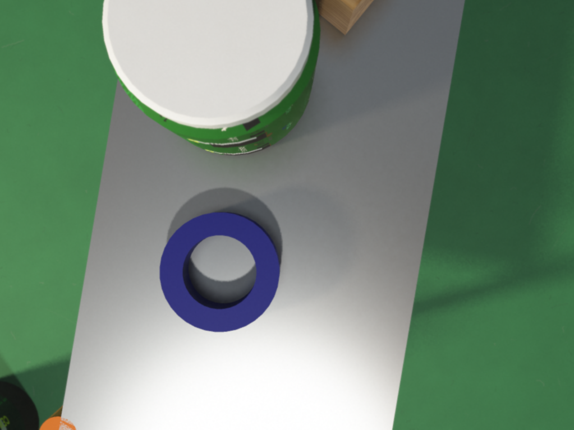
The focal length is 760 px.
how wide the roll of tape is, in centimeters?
5.2 centimeters

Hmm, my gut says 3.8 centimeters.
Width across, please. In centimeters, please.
5.2 centimeters

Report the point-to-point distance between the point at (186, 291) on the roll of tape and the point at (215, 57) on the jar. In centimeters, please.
12.7 centimeters

